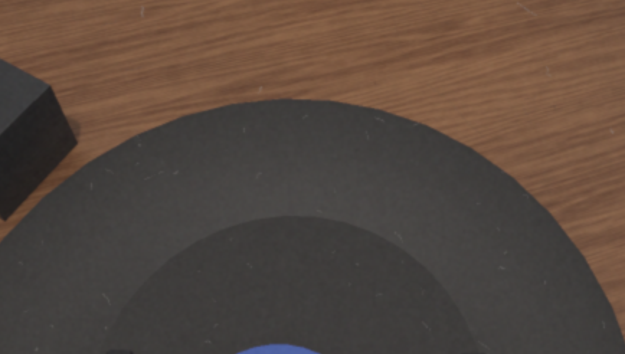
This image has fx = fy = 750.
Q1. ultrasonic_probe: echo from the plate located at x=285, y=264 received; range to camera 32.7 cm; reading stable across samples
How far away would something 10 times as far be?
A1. 327 cm

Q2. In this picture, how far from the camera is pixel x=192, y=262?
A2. 32.8 cm

